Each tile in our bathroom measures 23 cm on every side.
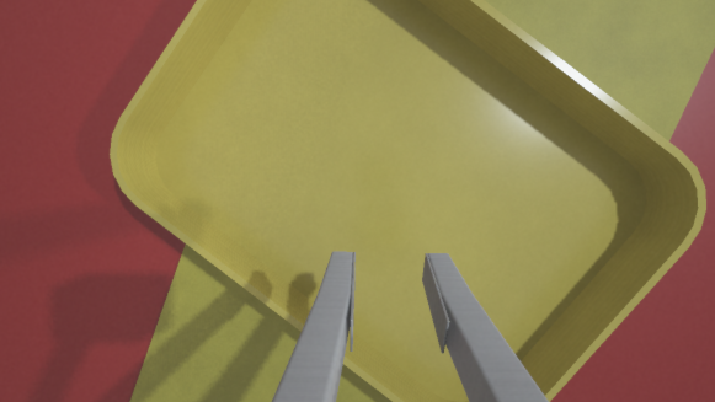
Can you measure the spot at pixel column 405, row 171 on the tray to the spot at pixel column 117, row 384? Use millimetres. 240
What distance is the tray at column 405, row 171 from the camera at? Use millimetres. 183
